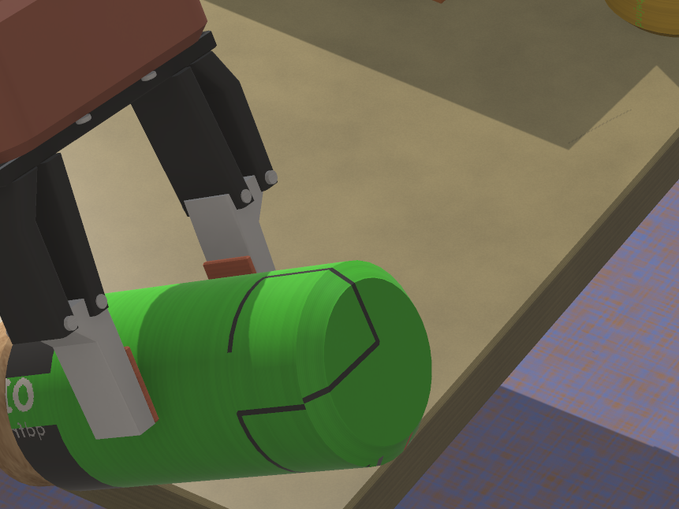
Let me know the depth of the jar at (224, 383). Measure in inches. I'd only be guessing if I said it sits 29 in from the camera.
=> It's roughly 40.5 in from the lens.
